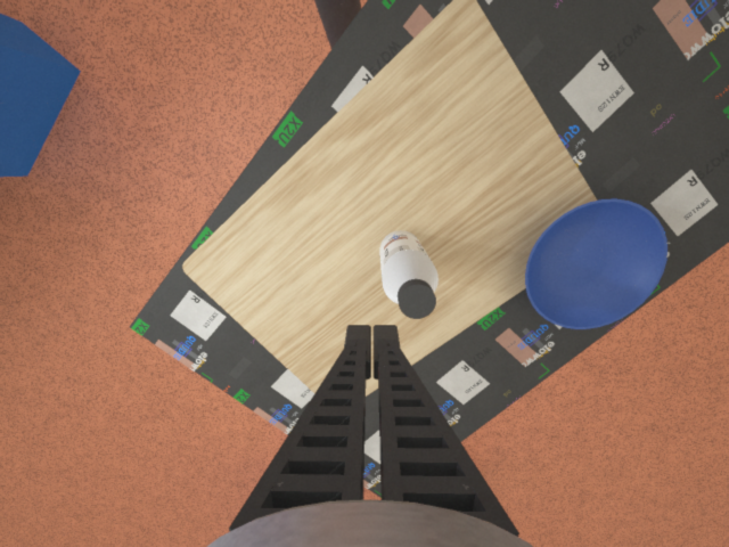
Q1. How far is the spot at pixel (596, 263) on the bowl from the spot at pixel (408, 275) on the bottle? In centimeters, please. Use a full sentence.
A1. The distance from the spot at pixel (596, 263) on the bowl to the spot at pixel (408, 275) on the bottle is 29 centimetres.

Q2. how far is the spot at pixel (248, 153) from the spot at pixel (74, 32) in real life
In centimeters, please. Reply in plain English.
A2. Straight-line distance, the spot at pixel (74, 32) to the spot at pixel (248, 153): 68 centimetres.

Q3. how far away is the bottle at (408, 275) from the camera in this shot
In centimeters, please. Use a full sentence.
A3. The scene depth at the bottle at (408, 275) is 26 centimetres.

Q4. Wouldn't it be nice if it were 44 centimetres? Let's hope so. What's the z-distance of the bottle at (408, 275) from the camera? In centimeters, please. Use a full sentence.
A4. The z-distance from the camera to the bottle at (408, 275) is 26 centimetres.

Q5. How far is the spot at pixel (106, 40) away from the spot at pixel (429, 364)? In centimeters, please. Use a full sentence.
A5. The 3D distance between the spot at pixel (106, 40) and the spot at pixel (429, 364) comes to 149 centimetres.

